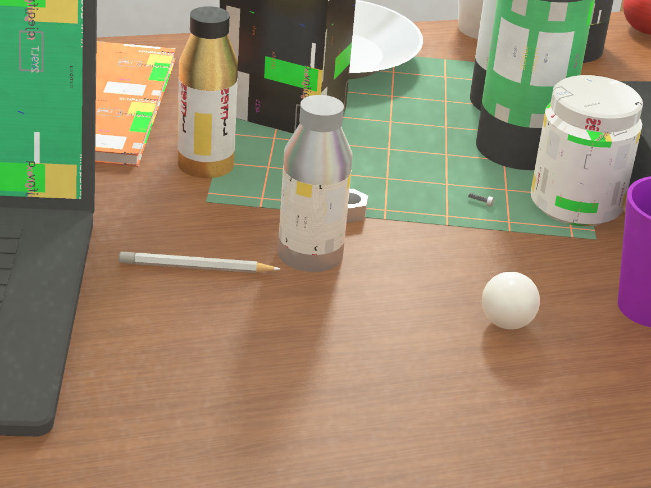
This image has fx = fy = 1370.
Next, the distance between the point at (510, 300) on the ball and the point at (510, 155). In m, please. 0.235
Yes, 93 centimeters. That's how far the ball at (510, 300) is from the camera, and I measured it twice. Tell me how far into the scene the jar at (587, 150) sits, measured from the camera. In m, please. 1.03
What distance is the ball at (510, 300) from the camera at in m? 0.93
